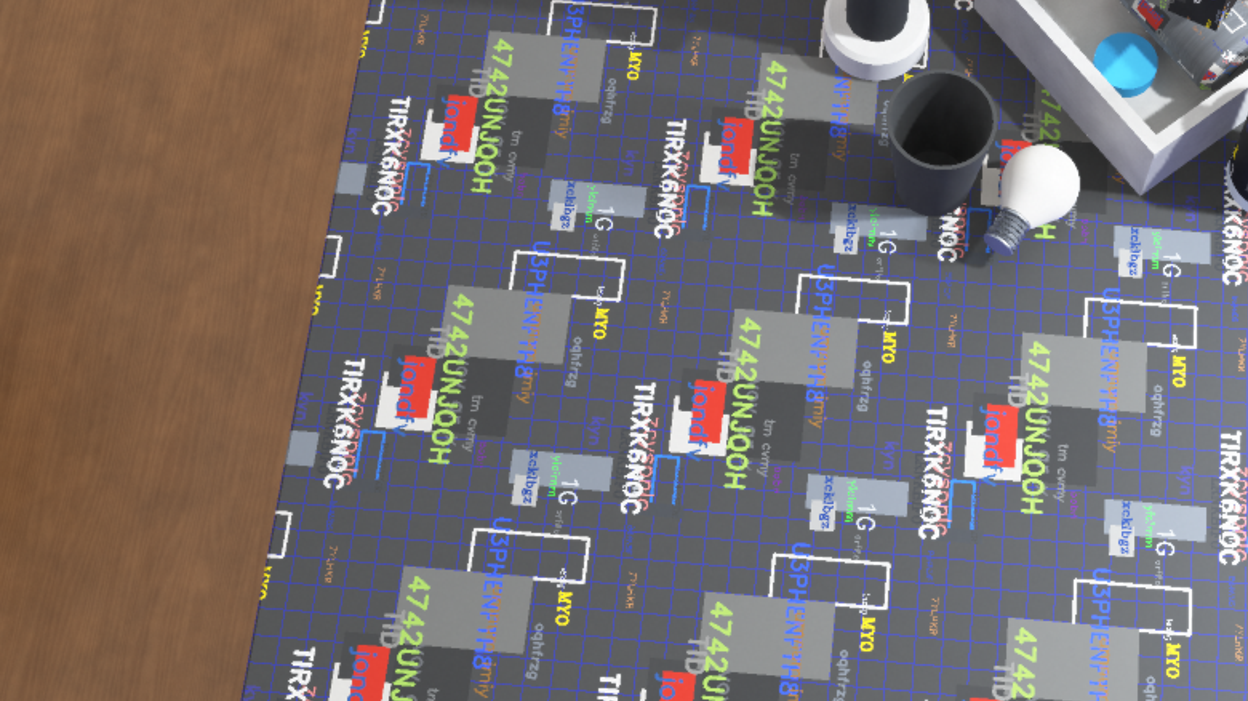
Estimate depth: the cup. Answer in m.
1.76 m.
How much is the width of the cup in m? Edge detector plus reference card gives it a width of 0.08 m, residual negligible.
0.08 m.
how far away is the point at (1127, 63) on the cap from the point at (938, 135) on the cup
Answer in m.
0.17 m.
